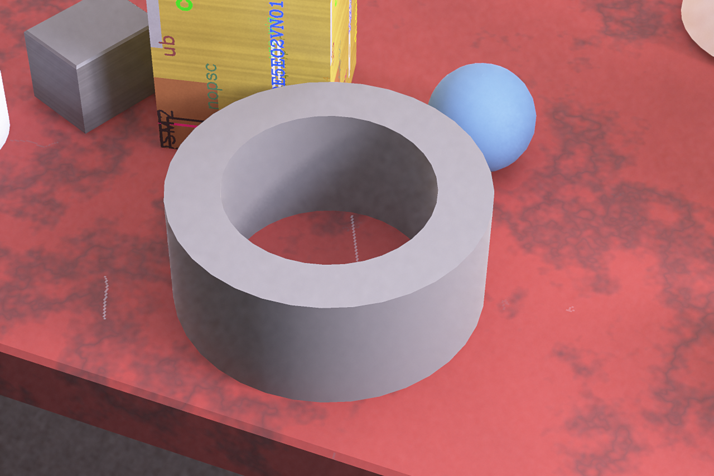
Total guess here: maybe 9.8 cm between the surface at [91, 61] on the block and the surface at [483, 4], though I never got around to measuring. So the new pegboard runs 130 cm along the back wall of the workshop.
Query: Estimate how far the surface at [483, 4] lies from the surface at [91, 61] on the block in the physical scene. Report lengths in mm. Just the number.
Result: 185
